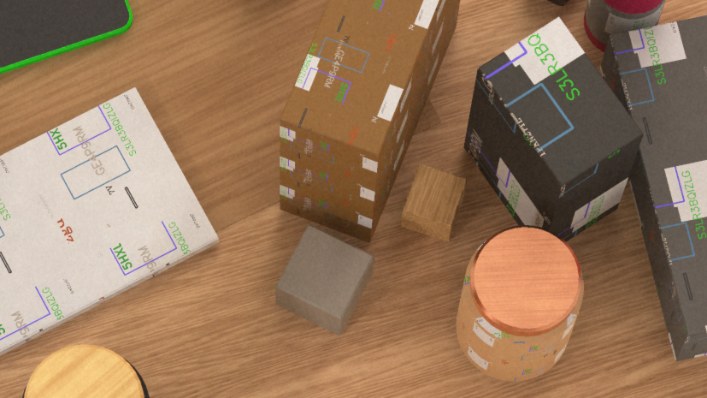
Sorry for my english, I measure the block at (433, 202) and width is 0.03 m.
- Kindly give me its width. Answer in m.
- 0.03 m
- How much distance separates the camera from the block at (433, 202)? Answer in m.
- 1.89 m
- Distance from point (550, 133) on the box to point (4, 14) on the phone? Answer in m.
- 0.36 m
